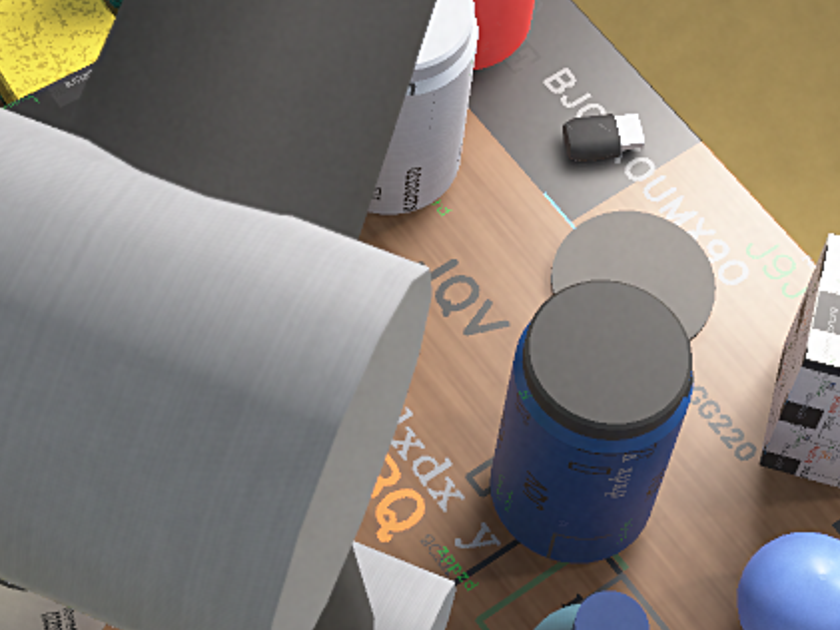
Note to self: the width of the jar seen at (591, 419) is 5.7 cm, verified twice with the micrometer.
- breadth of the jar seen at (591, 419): 5.7 cm
